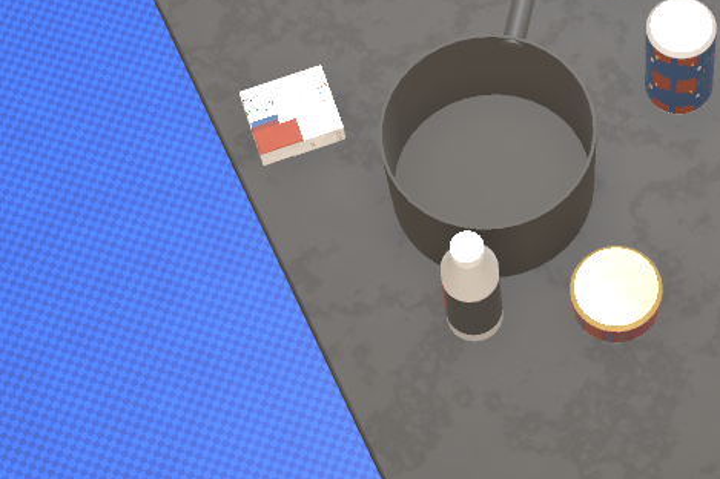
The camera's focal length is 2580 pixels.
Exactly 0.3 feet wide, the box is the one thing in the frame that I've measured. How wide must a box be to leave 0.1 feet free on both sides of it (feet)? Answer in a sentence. That comes to 0.5 feet.
